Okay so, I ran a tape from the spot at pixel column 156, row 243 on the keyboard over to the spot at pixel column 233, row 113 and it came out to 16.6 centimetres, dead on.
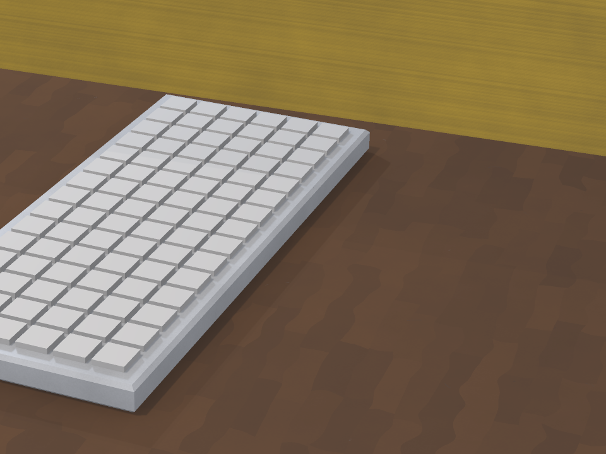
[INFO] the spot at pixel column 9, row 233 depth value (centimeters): 86.4
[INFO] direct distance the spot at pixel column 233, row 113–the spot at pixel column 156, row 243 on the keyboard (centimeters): 16.6
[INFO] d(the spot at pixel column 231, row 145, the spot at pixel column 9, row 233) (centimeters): 15.4
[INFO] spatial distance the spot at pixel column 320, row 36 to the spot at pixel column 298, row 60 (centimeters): 2.7
